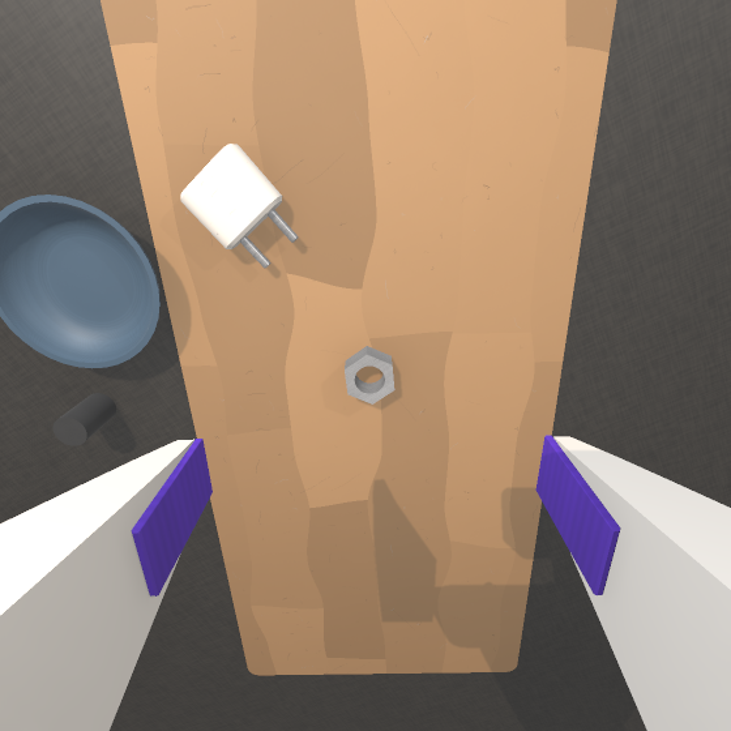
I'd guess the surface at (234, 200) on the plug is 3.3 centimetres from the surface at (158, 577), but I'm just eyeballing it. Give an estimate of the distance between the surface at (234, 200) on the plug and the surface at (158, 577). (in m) Approximately 0.16 m.
